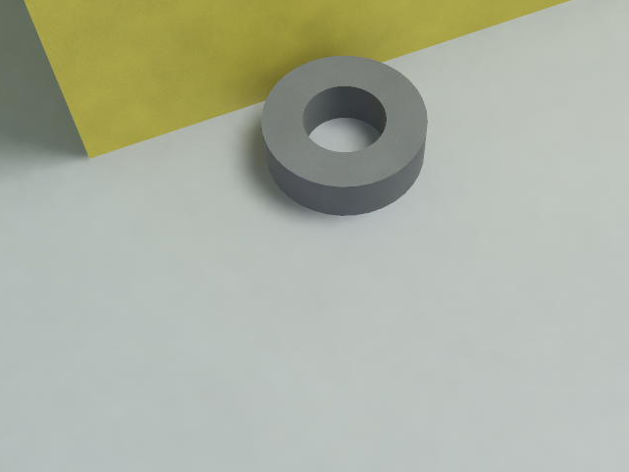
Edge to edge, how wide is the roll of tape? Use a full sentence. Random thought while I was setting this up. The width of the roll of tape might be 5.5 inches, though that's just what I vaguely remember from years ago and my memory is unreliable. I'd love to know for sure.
The span of the roll of tape from edge to edge is 2.4 inches.
